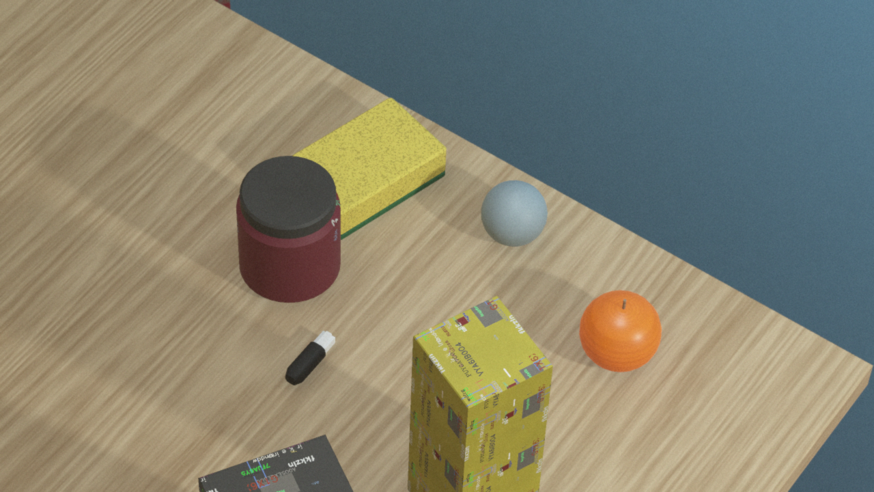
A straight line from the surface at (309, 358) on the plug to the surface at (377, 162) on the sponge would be 0.19 m long.
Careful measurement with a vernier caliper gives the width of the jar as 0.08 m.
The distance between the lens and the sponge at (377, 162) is 2.01 m.
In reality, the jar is 0.08 m wide.
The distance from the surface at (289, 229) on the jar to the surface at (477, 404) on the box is 0.29 m.
